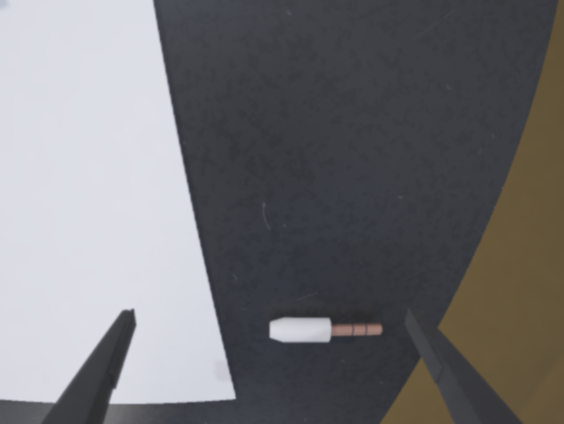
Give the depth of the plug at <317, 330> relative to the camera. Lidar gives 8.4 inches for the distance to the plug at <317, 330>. 8.4 inches
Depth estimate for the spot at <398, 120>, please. 7.3 inches
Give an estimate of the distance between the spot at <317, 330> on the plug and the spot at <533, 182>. 43.2 inches
